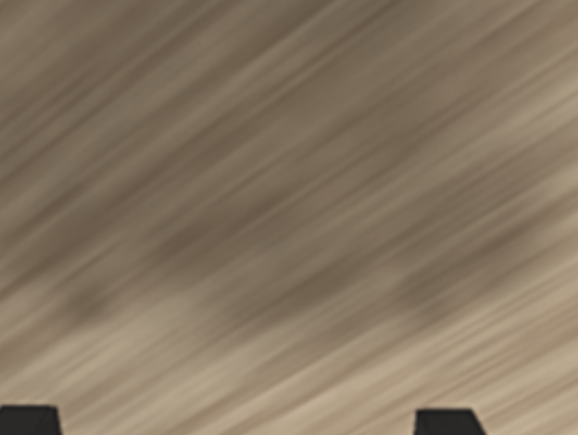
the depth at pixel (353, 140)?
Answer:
around 13.4 cm
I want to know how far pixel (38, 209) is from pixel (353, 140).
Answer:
around 7 cm
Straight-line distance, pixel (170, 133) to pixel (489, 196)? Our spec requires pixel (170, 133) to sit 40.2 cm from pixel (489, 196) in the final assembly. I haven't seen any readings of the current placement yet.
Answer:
around 7.1 cm
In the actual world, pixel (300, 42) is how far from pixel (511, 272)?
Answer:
around 7 cm
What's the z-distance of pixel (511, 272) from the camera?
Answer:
around 14.3 cm
